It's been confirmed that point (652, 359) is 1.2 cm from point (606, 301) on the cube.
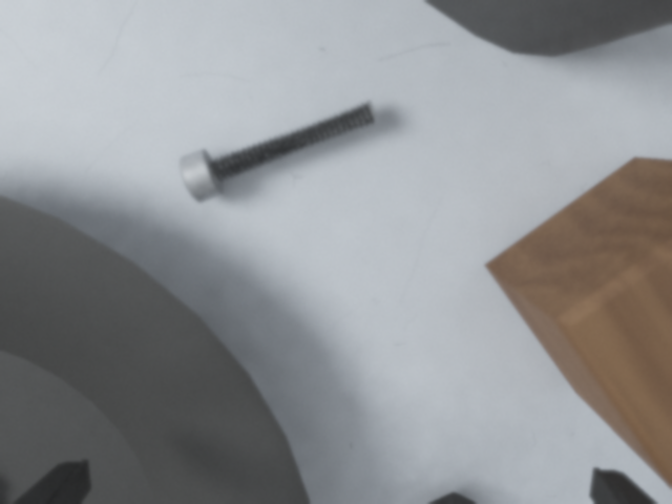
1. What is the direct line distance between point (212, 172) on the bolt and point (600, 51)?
7.9 cm
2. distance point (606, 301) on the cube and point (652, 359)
1.2 cm
